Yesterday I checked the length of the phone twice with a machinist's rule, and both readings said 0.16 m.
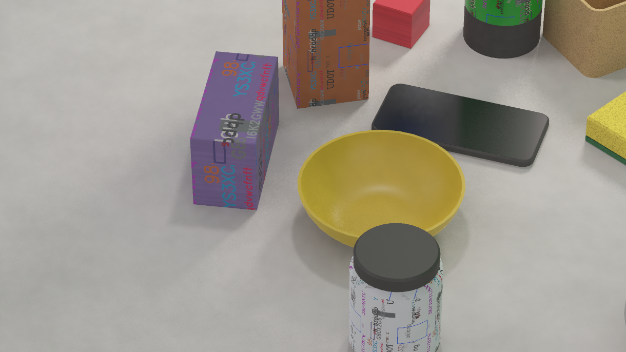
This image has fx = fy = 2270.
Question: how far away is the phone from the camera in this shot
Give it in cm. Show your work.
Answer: Actual span ≈ 16.0 cm (from the question)
Edges: (379, 107), (541, 142)
Apparent span = √((541 − 379)² + (142 − 107)²) = 166 px
Distance from the camera = focal length × actual span / apparent span = 2270 × 16.0 / 166 = 218.8 cm
